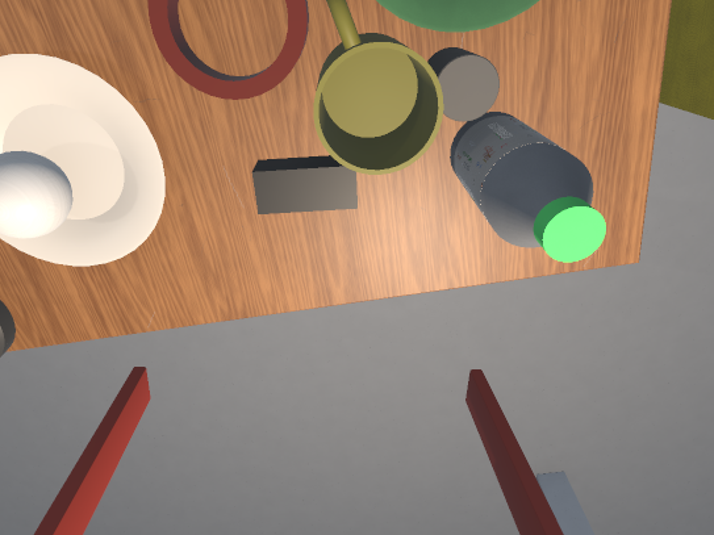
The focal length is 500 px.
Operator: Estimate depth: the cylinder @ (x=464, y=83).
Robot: Approximately 304 mm
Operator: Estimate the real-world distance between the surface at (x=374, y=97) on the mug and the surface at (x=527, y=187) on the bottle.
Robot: Approximately 141 mm
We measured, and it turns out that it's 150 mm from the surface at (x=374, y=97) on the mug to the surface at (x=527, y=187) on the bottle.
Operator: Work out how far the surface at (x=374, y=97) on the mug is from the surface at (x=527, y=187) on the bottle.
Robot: 150 mm
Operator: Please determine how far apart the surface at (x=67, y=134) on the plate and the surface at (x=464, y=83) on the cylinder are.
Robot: Approximately 304 mm
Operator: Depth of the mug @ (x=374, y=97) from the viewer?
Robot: Approximately 376 mm
